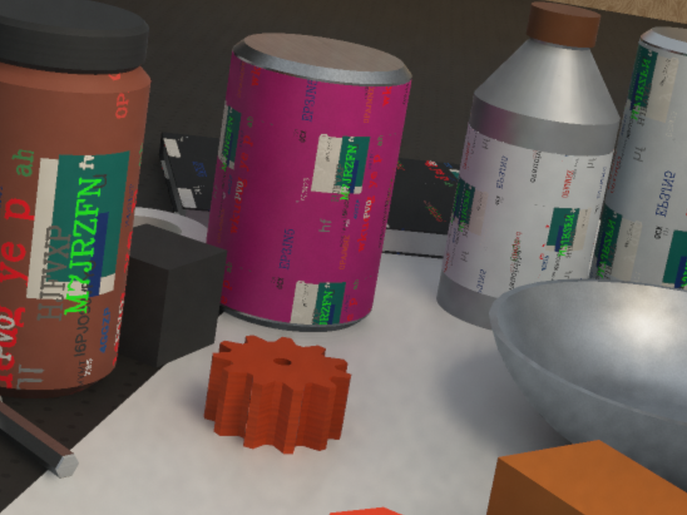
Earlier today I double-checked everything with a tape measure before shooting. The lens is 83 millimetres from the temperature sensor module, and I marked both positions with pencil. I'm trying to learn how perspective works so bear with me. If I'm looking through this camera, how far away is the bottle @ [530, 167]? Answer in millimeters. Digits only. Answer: 675
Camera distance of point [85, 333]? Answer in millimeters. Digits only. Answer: 553
